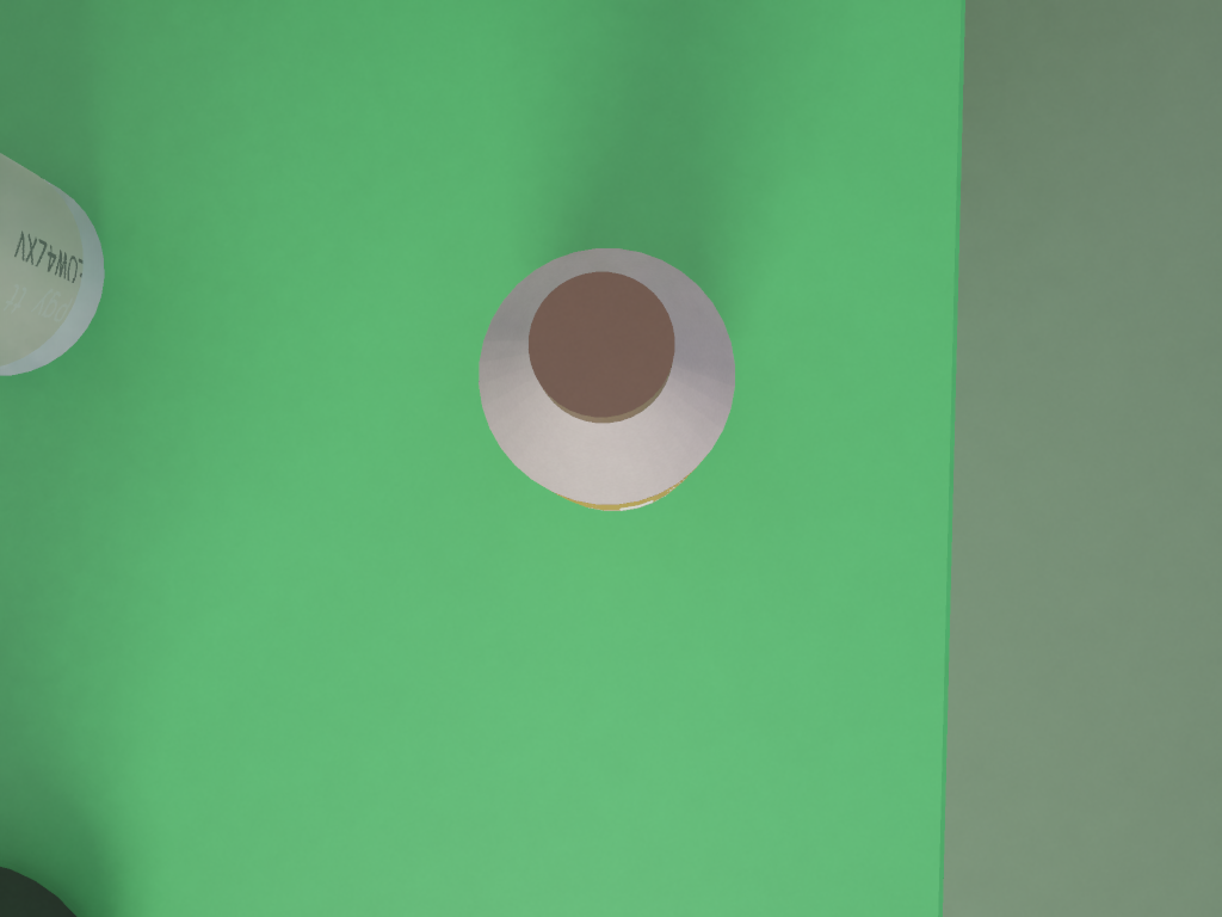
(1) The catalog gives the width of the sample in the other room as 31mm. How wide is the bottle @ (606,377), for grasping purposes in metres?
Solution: 0.061 m
